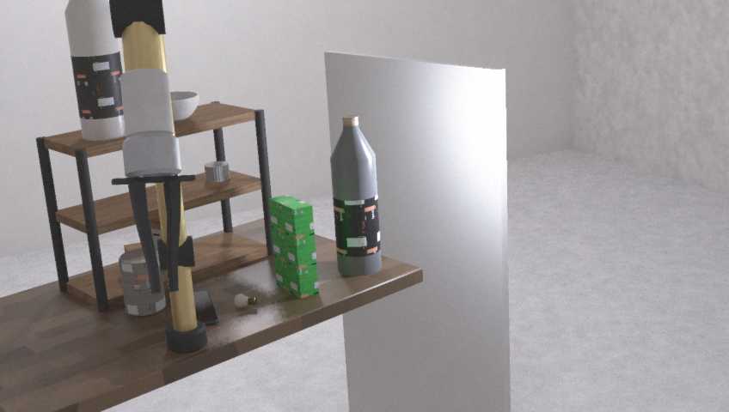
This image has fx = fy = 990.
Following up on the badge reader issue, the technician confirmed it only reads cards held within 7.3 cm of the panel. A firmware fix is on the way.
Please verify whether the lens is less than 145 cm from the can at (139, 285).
no

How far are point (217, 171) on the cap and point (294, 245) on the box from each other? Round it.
32 cm

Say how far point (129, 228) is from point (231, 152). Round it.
63 cm

